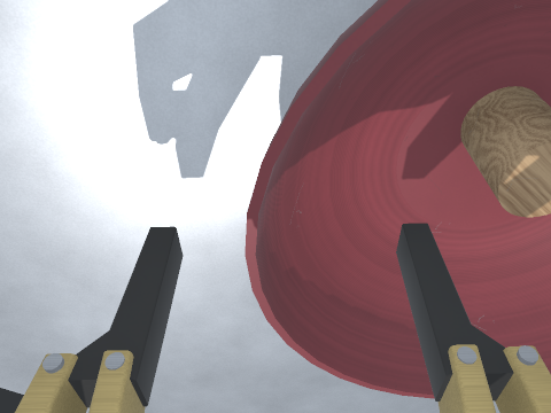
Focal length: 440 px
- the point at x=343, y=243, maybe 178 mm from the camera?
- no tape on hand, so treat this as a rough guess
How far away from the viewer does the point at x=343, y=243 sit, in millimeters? 177 mm
